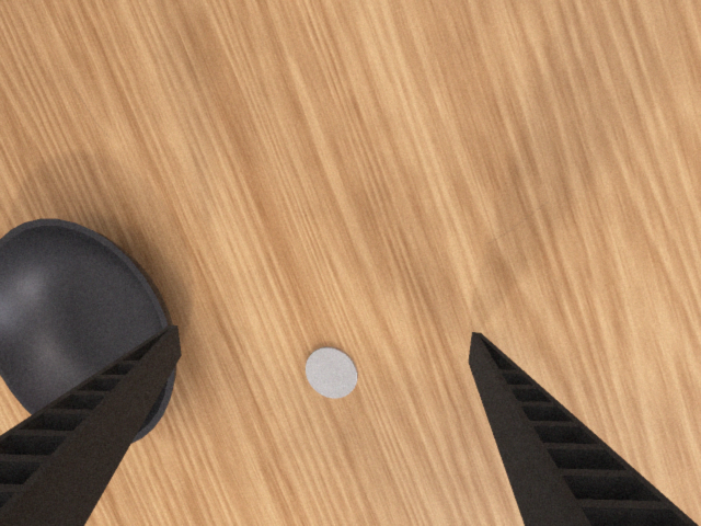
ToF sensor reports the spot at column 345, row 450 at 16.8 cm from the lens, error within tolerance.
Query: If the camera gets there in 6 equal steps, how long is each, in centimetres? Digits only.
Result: 2.8
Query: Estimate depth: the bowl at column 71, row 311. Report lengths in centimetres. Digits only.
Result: 18.8
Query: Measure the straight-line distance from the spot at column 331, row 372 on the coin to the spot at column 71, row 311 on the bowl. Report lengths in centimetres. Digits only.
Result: 11.1
